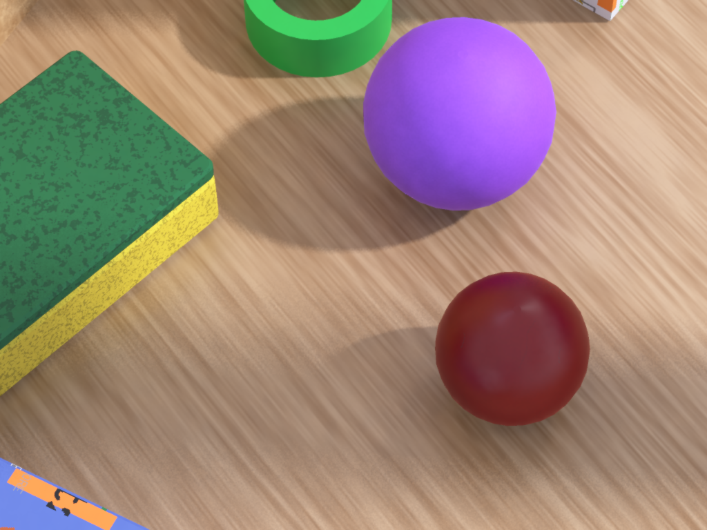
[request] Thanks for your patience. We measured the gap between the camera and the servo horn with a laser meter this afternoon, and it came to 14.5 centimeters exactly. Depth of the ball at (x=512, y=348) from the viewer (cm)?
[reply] 52.3 centimeters.
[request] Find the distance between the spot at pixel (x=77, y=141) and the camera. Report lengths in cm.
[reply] 57.5 centimeters.
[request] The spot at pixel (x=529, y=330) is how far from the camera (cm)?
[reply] 52.4 centimeters.
